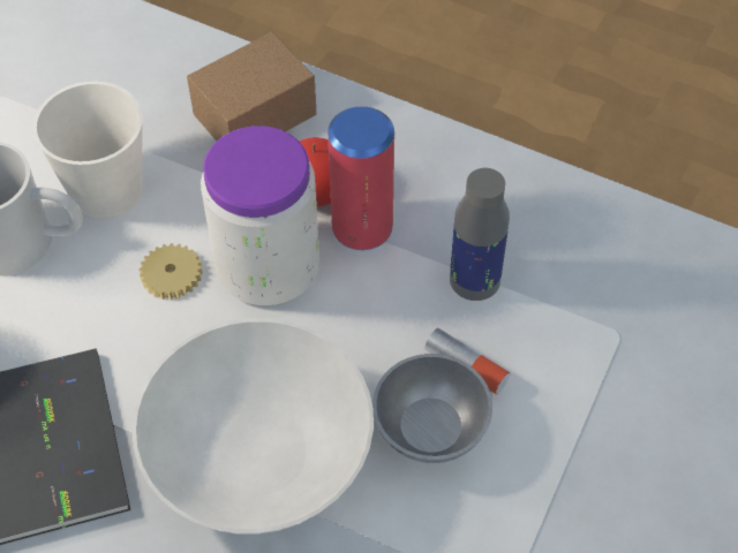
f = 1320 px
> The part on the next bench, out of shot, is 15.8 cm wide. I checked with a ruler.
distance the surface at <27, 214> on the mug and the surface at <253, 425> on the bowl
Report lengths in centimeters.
Around 25.8 cm.
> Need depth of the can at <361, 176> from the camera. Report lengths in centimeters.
Around 105.4 cm.
